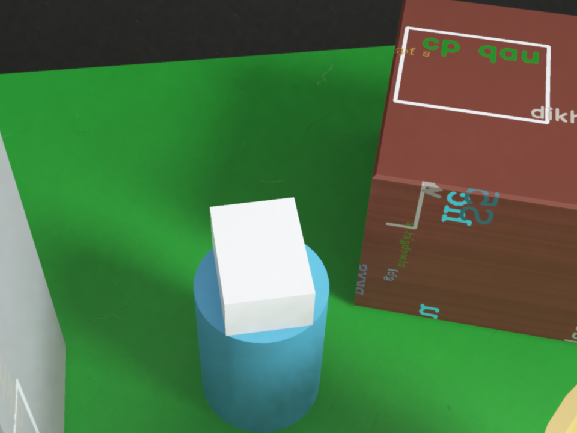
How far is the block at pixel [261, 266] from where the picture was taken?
About 203 millimeters.
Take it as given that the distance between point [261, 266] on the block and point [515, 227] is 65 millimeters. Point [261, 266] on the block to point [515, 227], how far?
From what you told me, 65 millimeters.
